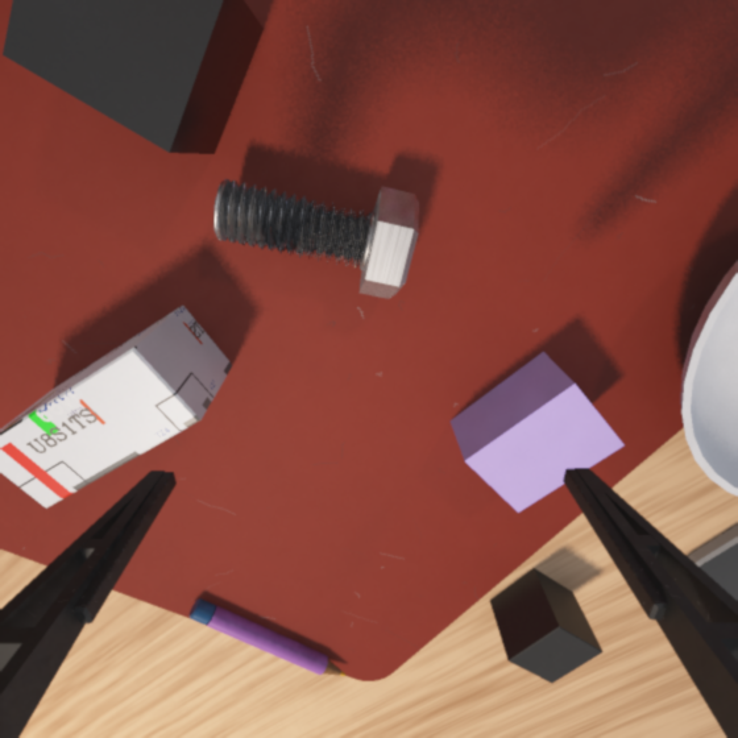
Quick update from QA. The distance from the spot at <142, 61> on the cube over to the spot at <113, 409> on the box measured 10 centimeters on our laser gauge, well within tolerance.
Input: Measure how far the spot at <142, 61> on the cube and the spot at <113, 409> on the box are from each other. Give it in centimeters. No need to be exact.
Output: 10 centimeters
